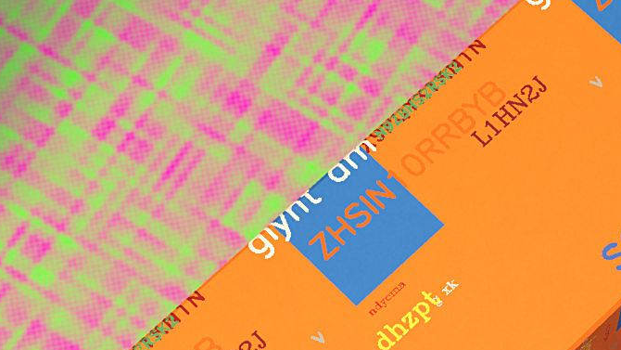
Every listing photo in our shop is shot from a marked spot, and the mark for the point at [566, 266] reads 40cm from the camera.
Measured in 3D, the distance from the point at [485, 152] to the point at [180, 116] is 22.8cm.
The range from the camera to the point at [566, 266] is 40cm.
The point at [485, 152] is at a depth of 40.9cm.
